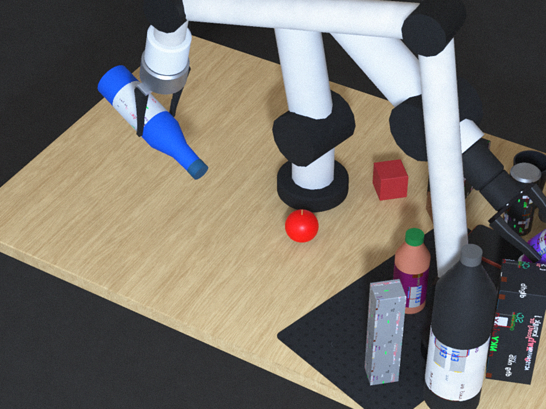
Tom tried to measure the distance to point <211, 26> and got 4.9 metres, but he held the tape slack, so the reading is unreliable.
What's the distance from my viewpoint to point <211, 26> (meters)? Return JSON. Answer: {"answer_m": 3.88}
